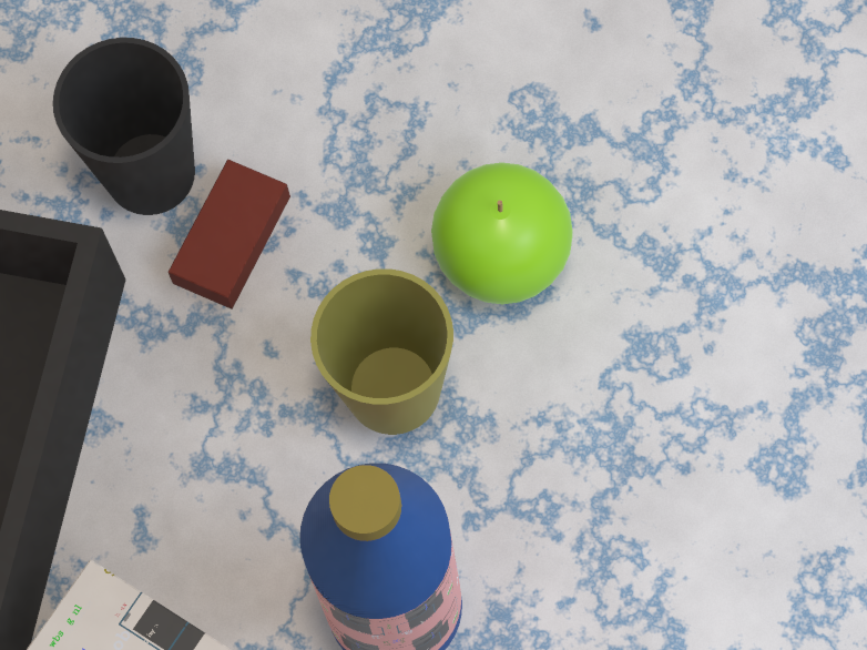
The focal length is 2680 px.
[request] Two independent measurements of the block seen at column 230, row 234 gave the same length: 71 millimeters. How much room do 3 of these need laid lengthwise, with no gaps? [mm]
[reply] 213 millimeters
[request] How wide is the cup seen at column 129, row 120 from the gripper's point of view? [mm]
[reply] 64 millimeters
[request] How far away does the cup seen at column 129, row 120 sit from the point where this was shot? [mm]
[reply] 1384 millimeters
